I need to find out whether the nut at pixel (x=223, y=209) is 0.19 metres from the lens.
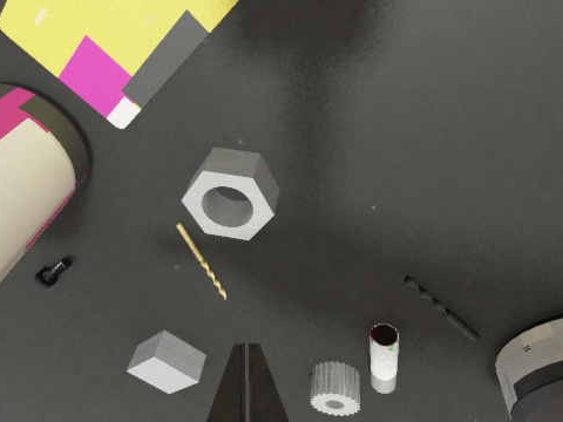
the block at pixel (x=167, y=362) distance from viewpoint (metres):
0.24
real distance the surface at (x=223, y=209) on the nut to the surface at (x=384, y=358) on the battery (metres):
0.12
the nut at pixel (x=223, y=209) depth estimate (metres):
0.16
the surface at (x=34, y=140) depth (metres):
0.13
